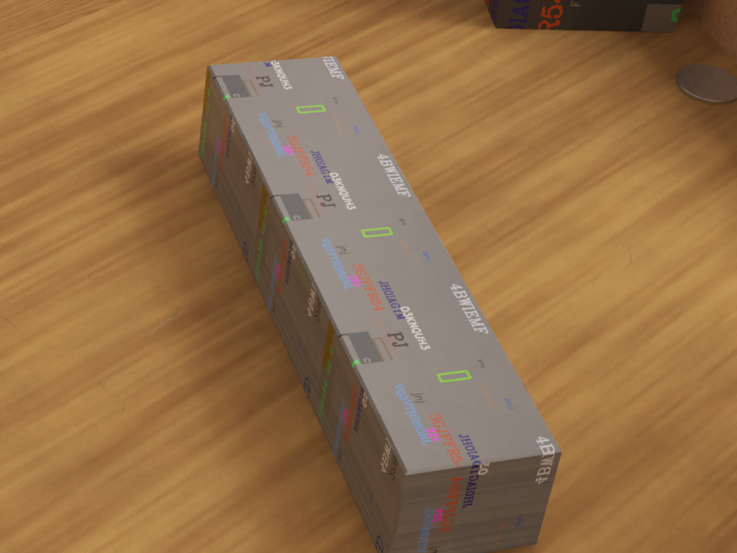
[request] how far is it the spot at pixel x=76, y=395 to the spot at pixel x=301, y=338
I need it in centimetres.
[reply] 6.9cm
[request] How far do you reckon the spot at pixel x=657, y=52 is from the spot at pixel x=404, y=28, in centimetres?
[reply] 10.1cm
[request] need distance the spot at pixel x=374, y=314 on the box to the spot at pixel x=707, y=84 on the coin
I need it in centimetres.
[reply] 24.6cm
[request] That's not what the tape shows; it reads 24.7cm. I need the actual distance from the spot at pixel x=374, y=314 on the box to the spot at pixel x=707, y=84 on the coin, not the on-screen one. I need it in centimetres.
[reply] 24.7cm
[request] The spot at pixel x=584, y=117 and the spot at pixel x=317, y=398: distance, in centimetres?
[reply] 20.3cm
